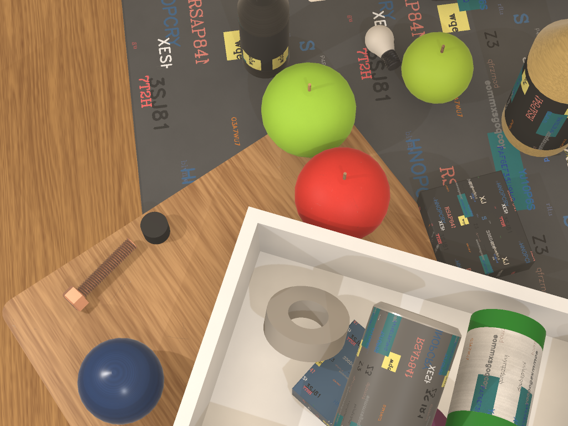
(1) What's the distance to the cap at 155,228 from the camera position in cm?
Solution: 85.6
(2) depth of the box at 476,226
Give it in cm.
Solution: 84.6
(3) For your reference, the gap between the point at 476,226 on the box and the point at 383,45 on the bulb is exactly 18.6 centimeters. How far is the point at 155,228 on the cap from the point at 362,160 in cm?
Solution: 18.2
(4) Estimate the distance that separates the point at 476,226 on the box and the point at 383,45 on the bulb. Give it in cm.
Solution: 18.6
